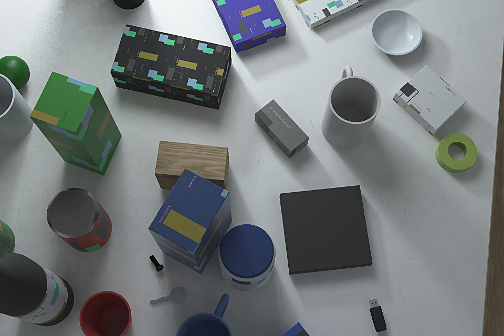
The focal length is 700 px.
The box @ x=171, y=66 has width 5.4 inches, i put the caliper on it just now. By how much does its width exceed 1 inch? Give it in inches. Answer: It works out to 4.4 inches.
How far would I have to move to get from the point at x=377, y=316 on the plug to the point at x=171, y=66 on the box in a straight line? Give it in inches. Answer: It comes to 26.5 inches.
